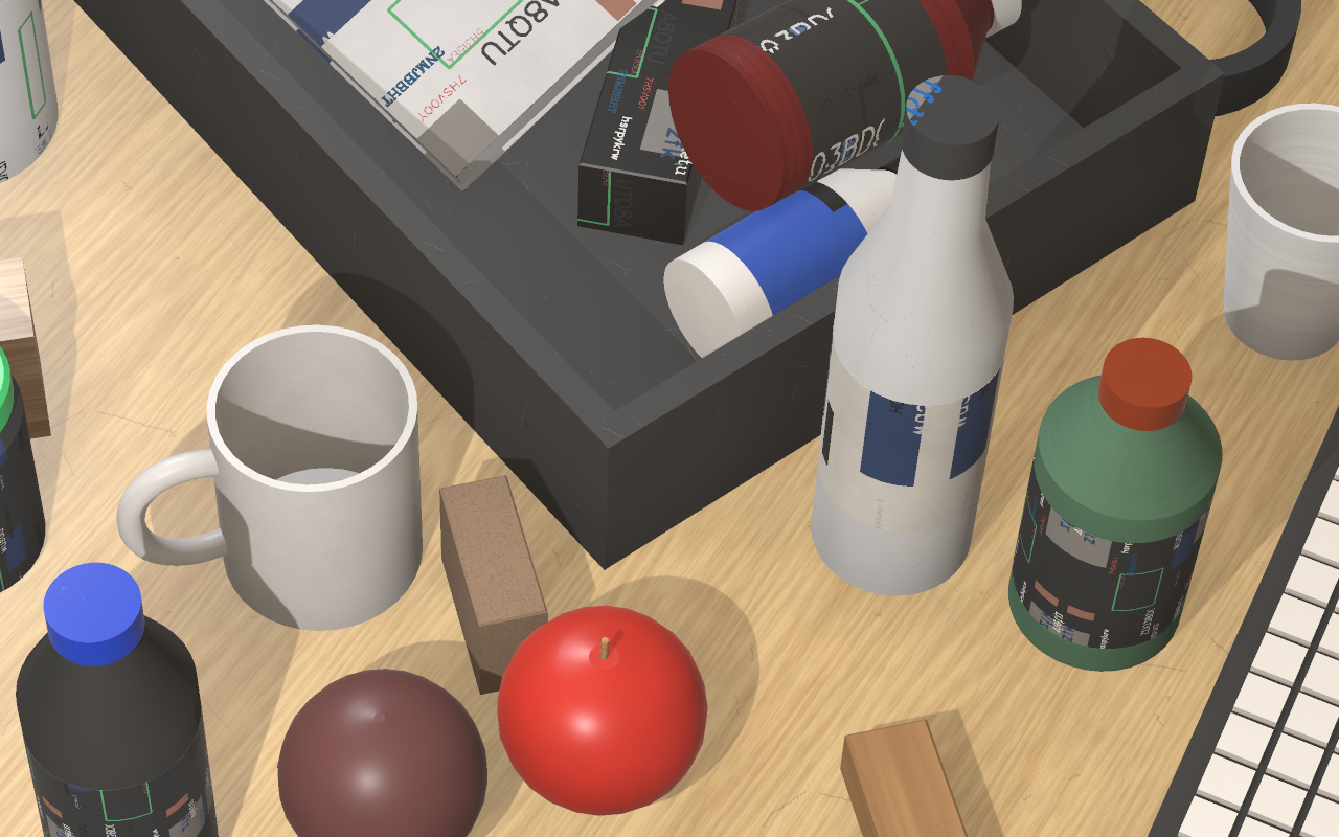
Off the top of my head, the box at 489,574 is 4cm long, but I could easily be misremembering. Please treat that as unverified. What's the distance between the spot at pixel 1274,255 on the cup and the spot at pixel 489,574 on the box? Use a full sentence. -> The direct distance between the spot at pixel 1274,255 on the cup and the spot at pixel 489,574 on the box works out to 32cm.
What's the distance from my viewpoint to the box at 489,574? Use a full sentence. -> The distance from the camera to the box at 489,574 is 123cm.
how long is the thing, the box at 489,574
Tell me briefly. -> Along its longest axis, the box at 489,574 measures 6cm.
